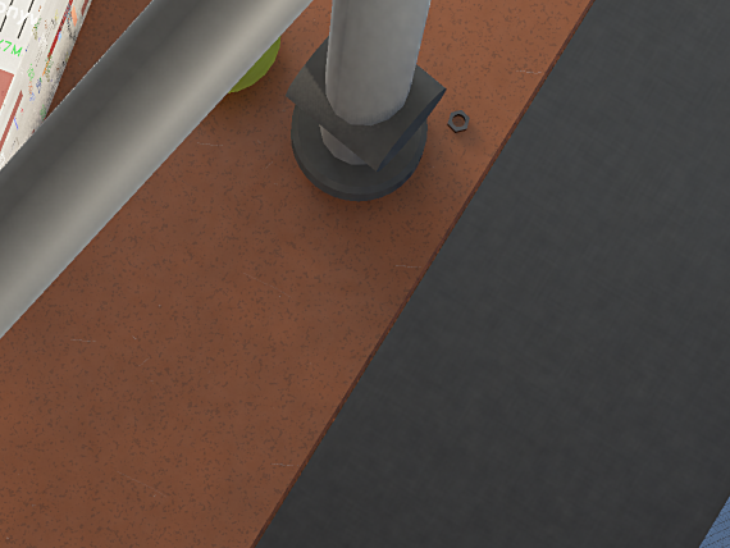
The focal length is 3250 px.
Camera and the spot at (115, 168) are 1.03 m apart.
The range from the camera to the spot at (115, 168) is 1.03 m.
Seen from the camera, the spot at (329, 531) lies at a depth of 2.01 m.
